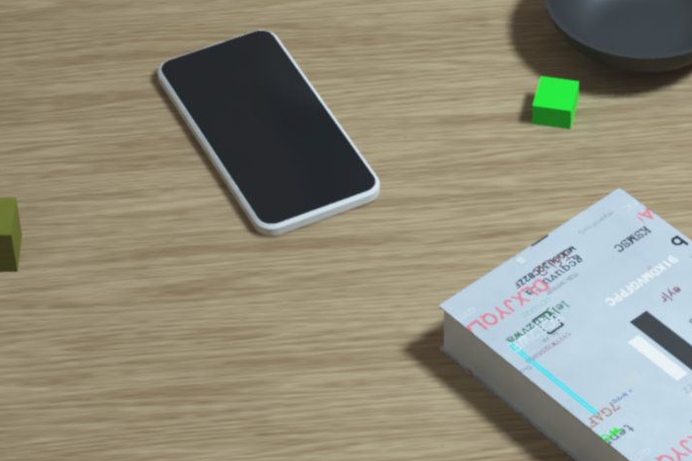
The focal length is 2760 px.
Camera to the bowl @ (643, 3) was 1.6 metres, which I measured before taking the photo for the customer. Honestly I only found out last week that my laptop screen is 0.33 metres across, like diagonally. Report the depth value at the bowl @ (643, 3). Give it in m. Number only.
1.6
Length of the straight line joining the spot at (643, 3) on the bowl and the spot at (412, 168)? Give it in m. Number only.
0.19
